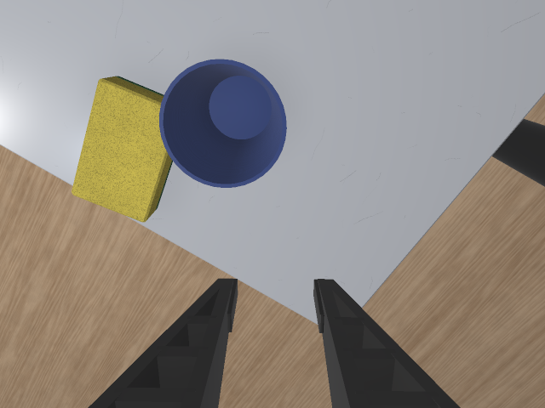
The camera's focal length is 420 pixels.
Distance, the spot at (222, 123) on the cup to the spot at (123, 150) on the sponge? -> about 9.2 centimeters
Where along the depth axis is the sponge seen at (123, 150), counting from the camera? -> about 37.2 centimeters
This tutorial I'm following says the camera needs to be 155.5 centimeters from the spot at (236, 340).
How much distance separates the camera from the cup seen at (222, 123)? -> about 39.1 centimeters
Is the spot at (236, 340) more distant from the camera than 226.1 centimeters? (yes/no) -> no
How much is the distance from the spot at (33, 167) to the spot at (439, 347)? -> about 152.1 centimeters
